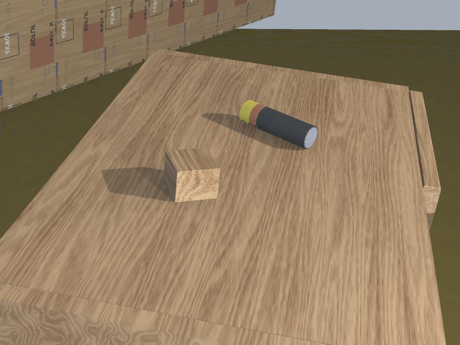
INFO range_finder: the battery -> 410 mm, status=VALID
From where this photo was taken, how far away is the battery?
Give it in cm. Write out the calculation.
Distance from the camera ~ 41.0 cm, as given
No estimate is needed, so the answer is 41.0 cm.
